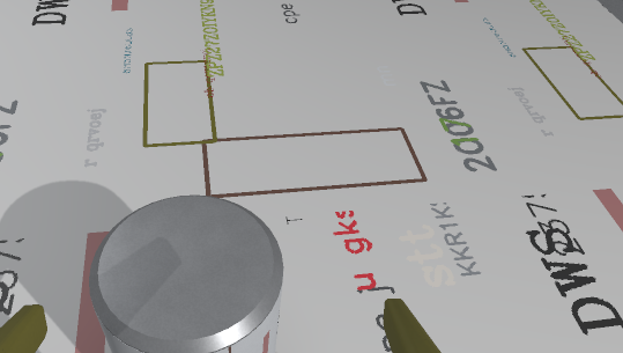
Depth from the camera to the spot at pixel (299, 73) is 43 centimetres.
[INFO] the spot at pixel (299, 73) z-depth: 43 centimetres
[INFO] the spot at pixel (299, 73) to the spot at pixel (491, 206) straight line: 18.2 centimetres
